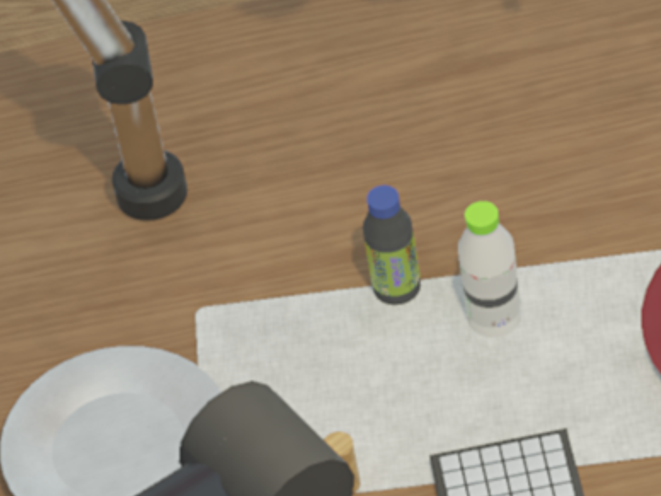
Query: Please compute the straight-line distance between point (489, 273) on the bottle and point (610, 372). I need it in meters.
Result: 0.15 meters
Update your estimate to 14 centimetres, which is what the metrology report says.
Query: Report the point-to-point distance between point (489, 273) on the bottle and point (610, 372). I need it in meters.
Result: 0.14 meters
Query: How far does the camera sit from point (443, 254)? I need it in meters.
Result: 3.26 meters
